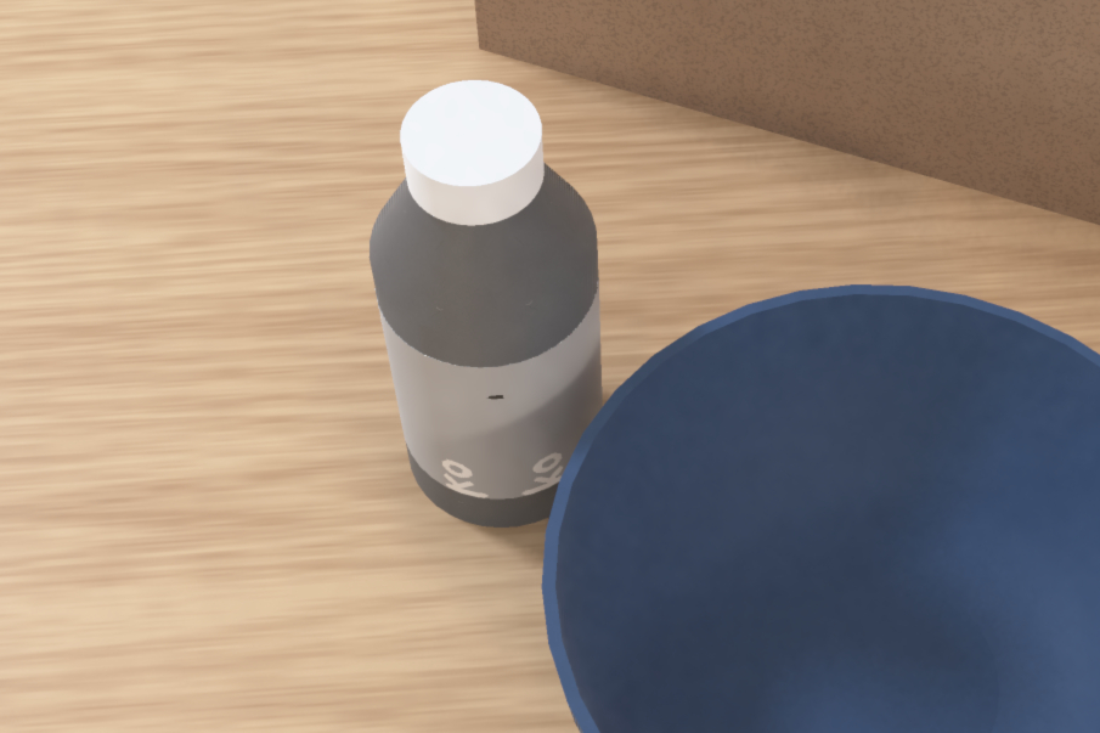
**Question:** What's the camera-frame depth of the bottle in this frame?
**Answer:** Depth: 39.2 cm.

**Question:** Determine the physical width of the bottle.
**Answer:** I'd estimate 5 cm.

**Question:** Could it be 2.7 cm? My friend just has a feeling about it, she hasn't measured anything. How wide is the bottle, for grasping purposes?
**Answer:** roughly 5 cm

